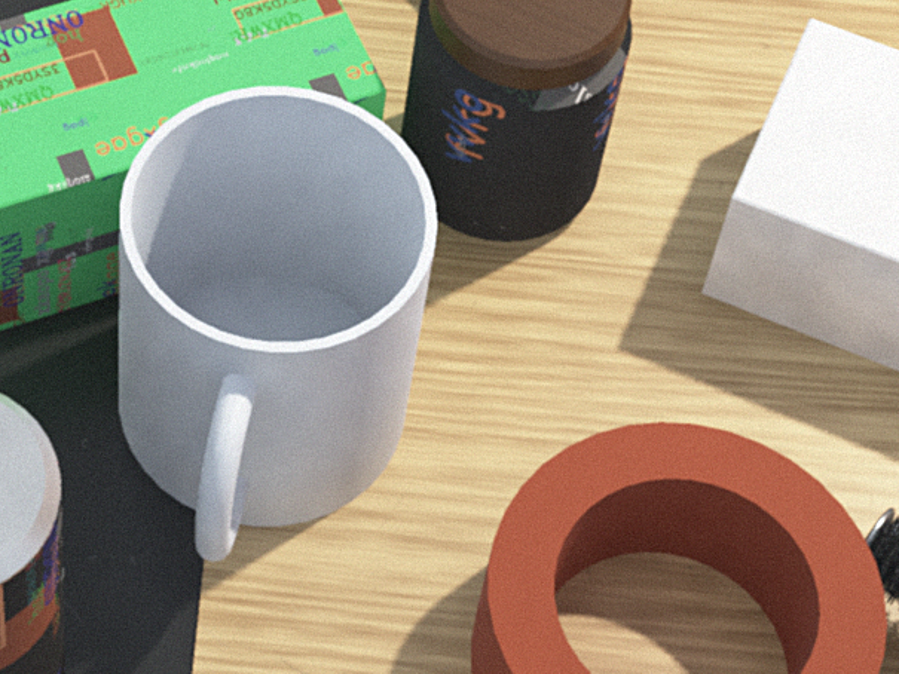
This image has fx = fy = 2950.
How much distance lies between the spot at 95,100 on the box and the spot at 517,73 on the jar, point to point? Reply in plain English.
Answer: As the crow flies, the spot at 95,100 on the box to the spot at 517,73 on the jar is 5.1 inches.
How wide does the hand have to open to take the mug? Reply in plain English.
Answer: The width across the mug works out to 3.5 inches.
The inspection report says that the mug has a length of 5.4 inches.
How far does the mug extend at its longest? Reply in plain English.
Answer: The overall length of the mug works out to 5.4 inches.
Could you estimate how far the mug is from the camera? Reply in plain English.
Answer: The depth of the mug is 37.3 inches.
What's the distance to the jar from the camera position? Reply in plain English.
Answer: The scene depth at the jar is 35 inches.
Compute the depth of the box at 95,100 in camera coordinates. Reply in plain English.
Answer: The scene depth at the box at 95,100 is 35.9 inches.
